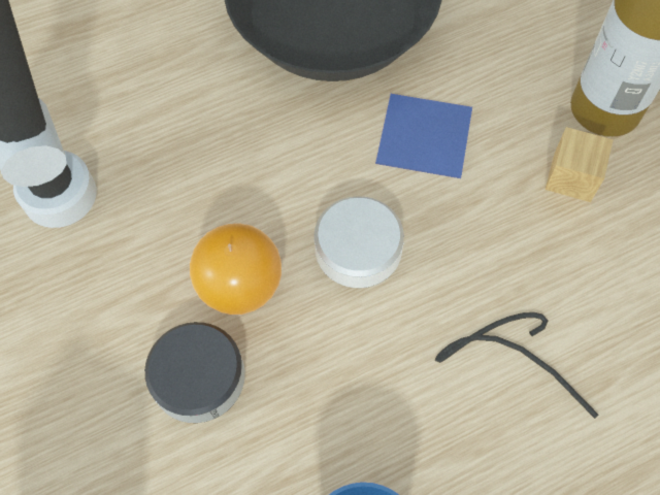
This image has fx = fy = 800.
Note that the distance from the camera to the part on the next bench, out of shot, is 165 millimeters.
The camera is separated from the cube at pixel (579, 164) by 766 millimeters.
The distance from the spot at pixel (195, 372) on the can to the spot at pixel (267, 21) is 424 millimeters.
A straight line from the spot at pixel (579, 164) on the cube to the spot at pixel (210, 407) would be 413 millimeters long.
